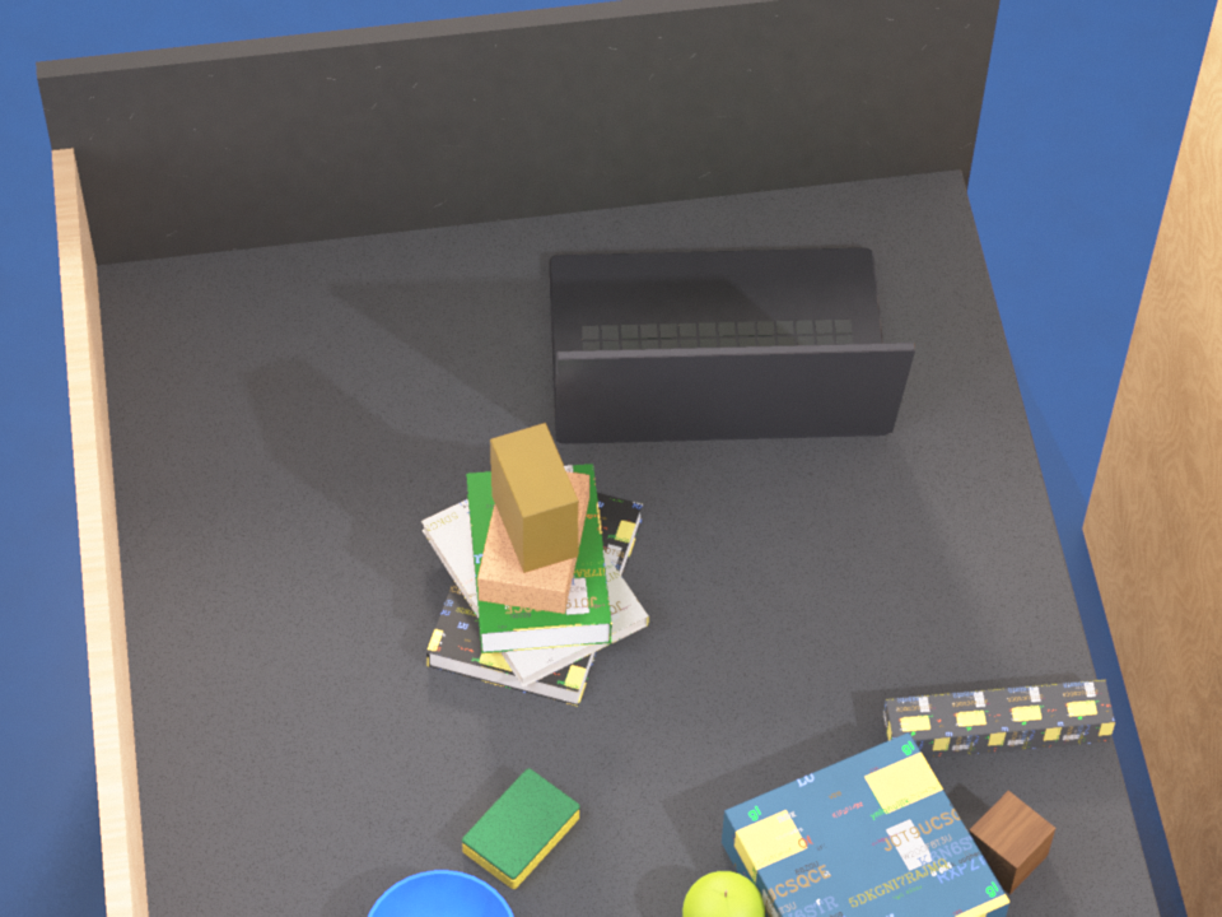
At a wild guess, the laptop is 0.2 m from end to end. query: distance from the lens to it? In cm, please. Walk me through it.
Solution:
True size ~ 32.2 cm
Opposite edges: (552, 349), (883, 341)
Size in the image = sqrt((883 - 552)**2 + (349 - 341)**2) = 331 px
Focal length ~ 3240 px
Distance from the camera = focal length * true size / size in the image = 3240 * 32.2 / 331 = 315.2 cm
